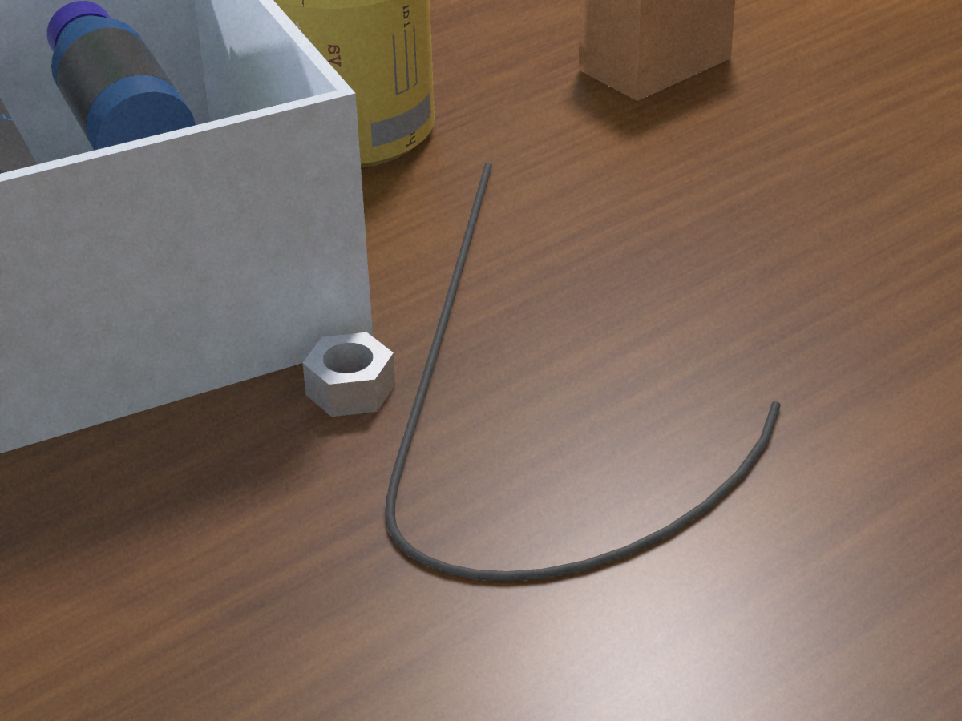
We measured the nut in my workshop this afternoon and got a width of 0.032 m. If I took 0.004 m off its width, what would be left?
That comes to 0.028 m.
